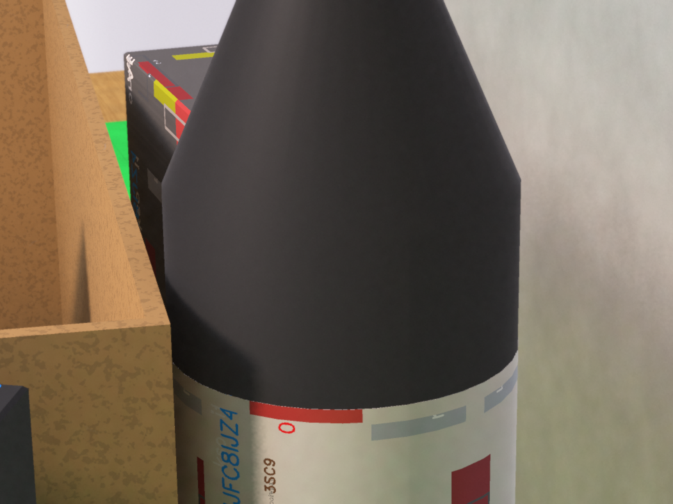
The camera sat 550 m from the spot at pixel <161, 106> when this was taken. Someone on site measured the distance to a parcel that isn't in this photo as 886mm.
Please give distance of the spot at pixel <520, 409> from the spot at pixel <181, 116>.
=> Roughly 599mm
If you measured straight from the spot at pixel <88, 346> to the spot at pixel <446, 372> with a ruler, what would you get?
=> Roughly 72mm
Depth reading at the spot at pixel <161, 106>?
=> That 550 m doesn't fit this picture. I'd estimate 549mm.
